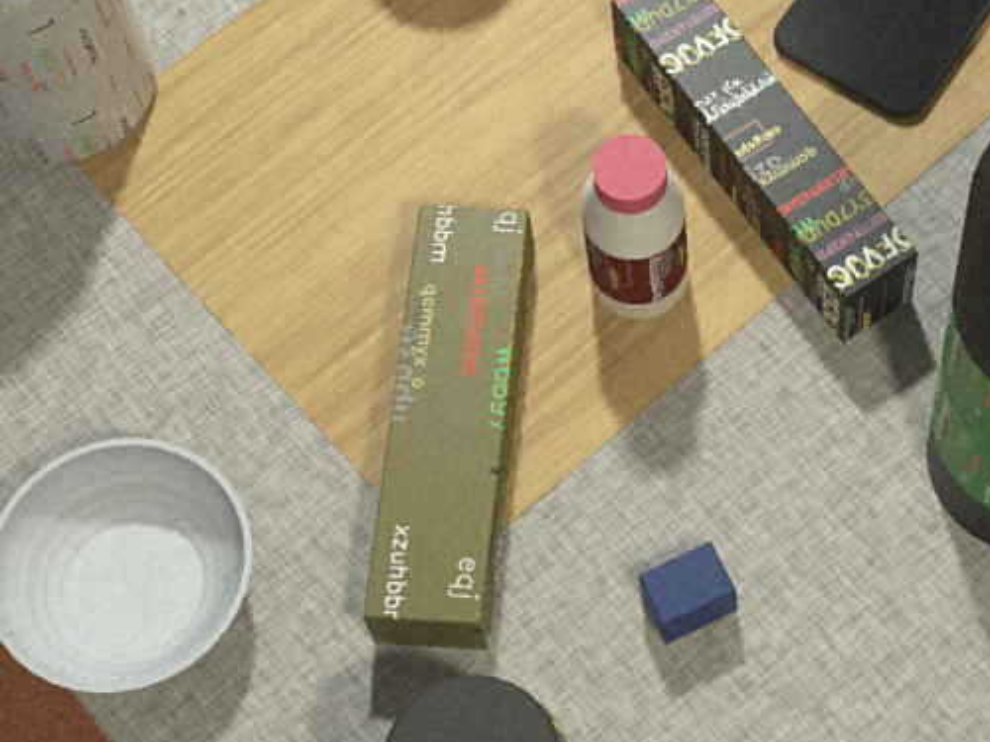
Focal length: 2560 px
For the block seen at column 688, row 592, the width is 3.4 centimeters.
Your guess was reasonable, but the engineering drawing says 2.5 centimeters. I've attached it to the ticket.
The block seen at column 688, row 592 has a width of 2.5 centimeters.
